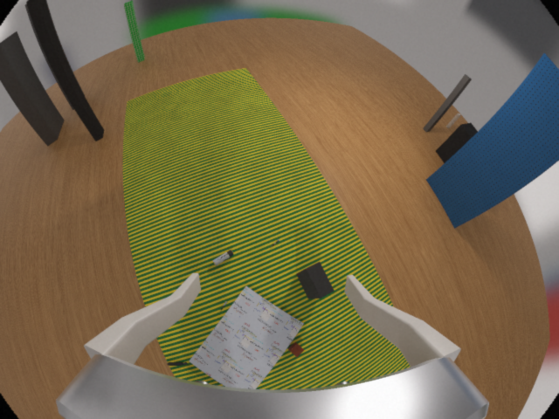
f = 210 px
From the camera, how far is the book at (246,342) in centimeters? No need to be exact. approx. 38 cm
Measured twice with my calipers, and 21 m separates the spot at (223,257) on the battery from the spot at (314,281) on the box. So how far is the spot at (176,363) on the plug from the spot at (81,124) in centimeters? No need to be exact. approx. 248 cm
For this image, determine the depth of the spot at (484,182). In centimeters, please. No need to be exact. approx. 102 cm
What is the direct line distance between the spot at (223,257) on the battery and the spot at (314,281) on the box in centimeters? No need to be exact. 21 m can't be right. It looks like about 21 cm.
